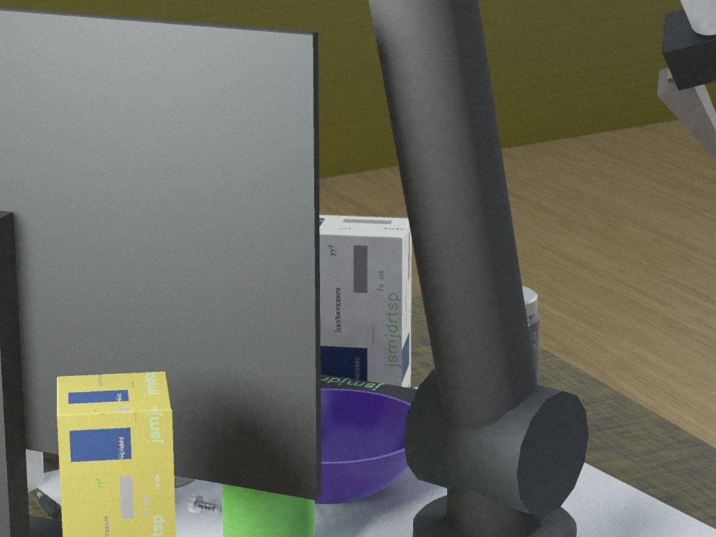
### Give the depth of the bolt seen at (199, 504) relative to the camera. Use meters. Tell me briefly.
1.62m.

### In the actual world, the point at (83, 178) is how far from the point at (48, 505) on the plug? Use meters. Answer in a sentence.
My estimate is 0.34m.

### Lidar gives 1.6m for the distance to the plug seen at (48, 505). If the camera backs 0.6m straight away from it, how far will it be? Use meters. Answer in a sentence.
That would be 2.2m.

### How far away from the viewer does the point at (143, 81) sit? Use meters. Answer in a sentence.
That's 1.33m.

